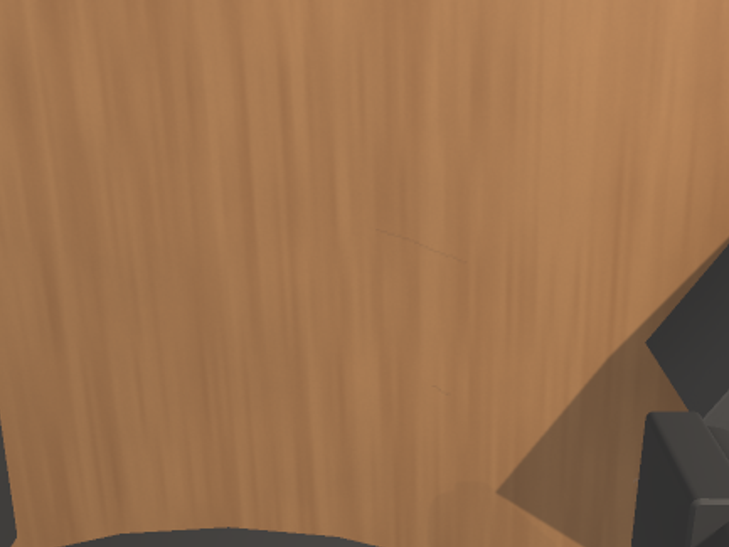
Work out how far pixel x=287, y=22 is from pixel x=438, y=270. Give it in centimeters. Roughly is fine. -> I get 7 cm.
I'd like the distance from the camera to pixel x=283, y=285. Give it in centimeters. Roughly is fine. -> The depth is 23 cm.
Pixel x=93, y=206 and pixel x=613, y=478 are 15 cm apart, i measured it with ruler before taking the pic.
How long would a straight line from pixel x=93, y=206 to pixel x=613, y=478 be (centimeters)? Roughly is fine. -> According to the information above, 15 cm.
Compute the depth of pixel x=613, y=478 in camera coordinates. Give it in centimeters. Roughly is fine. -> The camera is 25 cm from pixel x=613, y=478.
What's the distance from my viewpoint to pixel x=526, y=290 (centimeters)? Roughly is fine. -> The depth is 23 cm.
